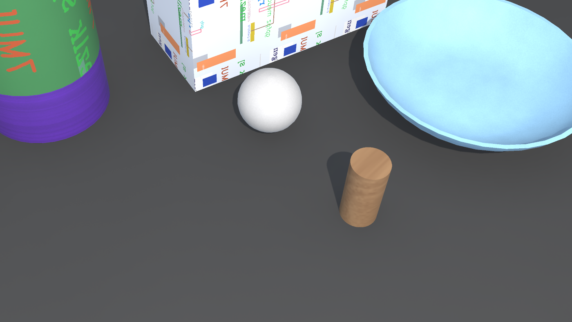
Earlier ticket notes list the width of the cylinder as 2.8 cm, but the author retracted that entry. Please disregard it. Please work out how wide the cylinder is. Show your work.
Distance from the camera ≈ 32.7 cm
Opposite edges: (345, 182), (384, 192)
Apparent span = √((384 − 345)² + (192 − 182)²) = 40 px
Focal length ≈ 620 px
Physical span = distance from the camera × apparent span ÷ focal length = 32.7 × 40 ÷ 620 = 2.1 cm
